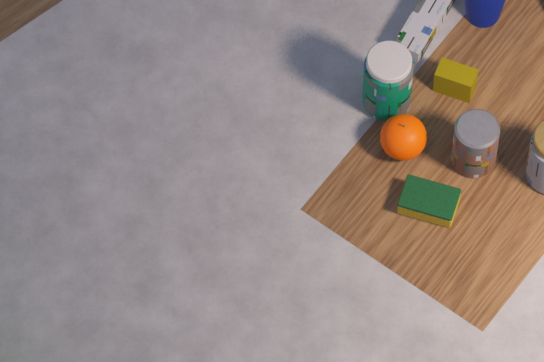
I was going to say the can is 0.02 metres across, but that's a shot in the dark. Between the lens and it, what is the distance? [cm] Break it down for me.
True size ≈ 7.3 cm
Opposite edges: (453, 140), (498, 145)
Size in pixels = √((498 − 453)² + (145 − 140)²) = 45 px
Focal length ≈ 2550 px
Distance from the camera = focal length × true size / size in pixels = 2550 × 7.3 / 45 = 413.7 cm
